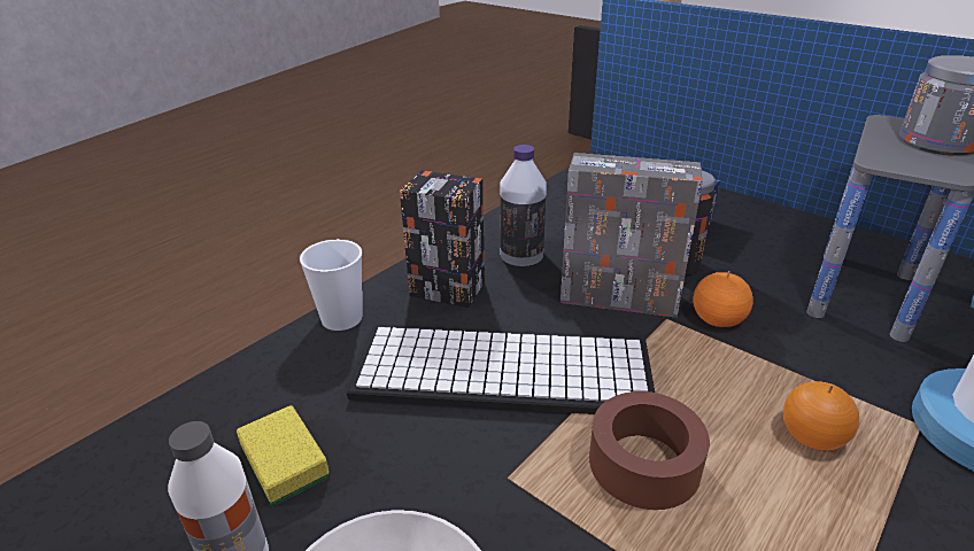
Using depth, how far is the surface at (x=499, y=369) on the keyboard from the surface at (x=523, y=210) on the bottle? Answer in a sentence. The vector from the surface at (x=499, y=369) on the keyboard to the surface at (x=523, y=210) on the bottle has a length of 0.275 m.
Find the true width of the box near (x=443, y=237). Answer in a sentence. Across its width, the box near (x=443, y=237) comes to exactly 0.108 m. The box near (x=443, y=237) has a width of 0.108 m.
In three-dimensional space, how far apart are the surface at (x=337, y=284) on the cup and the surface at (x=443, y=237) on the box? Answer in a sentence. From the surface at (x=337, y=284) on the cup to the surface at (x=443, y=237) on the box it is 0.154 m.
